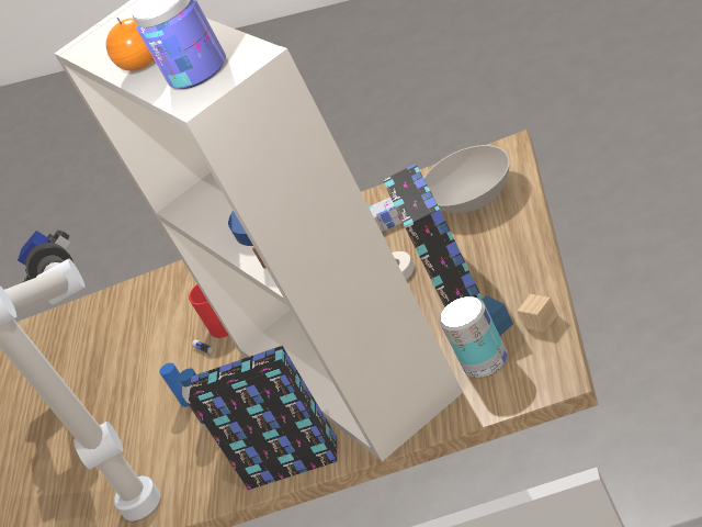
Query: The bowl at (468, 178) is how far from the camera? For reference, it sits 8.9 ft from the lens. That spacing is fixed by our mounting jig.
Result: 8.9 ft
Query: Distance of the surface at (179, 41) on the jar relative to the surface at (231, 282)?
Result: 2.3 ft
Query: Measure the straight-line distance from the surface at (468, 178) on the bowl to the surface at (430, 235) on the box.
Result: 1.3 ft
